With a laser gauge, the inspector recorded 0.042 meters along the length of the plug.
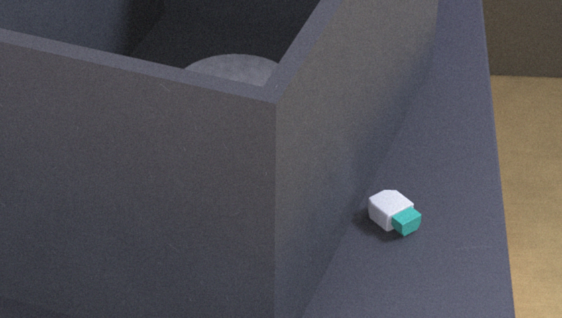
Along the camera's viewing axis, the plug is 1.084 meters out.
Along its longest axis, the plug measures 0.042 meters.
